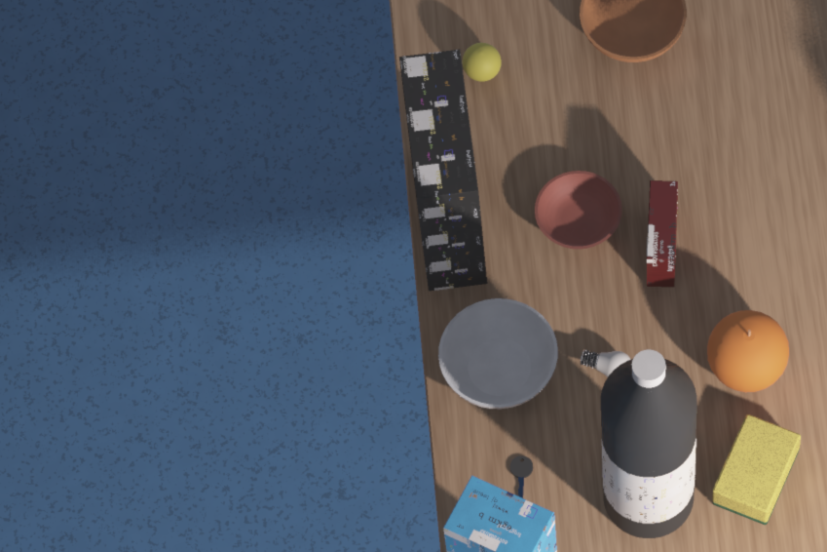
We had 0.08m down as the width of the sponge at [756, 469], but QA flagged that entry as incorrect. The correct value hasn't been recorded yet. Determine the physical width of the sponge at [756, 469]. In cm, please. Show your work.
Depth ≈ 334.9 cm
Endpoints: (728, 457), (784, 481)
Apparent size = √((784 - 728)² + (481 - 457)²) = 61 px
Focal length ≈ 3480 px
Physical size = depth · apparent size / focal length = 334.9 · 61 / 3480 = 5.9 cm
